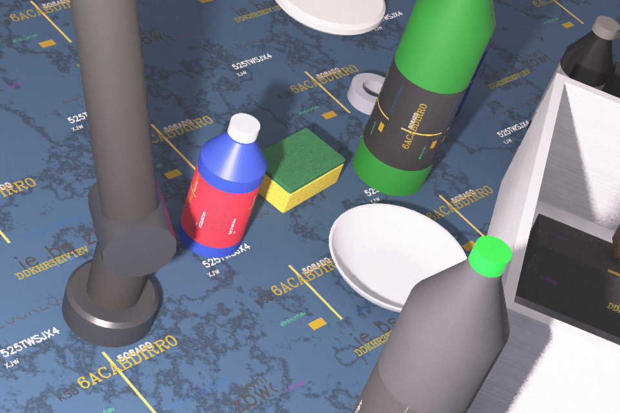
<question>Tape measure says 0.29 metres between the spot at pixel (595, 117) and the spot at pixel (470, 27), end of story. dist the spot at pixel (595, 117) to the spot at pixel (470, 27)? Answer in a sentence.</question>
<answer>I get 0.29 metres.</answer>
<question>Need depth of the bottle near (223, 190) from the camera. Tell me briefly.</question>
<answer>1.77 metres.</answer>
